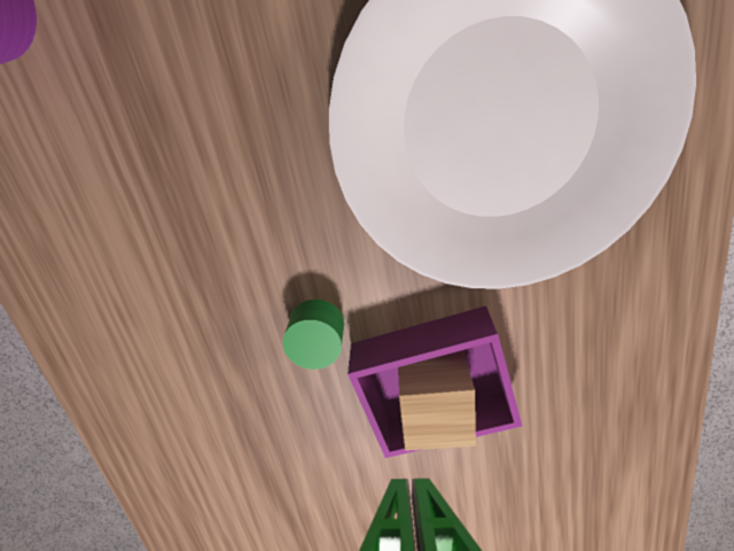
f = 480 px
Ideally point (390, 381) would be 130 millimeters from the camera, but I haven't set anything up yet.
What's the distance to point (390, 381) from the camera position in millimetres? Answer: 375 millimeters
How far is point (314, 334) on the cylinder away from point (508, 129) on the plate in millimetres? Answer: 182 millimeters
